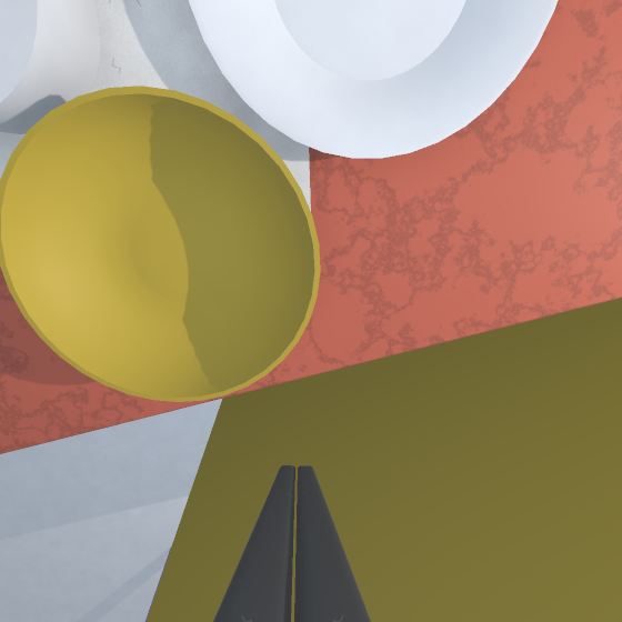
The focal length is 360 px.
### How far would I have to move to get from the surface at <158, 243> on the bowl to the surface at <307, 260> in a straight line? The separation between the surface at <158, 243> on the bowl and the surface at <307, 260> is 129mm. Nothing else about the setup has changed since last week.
A straight line from the surface at <158, 243> on the bowl to the surface at <307, 260> would be 129mm long.

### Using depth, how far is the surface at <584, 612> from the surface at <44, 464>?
The Euclidean distance from the surface at <584, 612> to the surface at <44, 464> measures 2130mm.

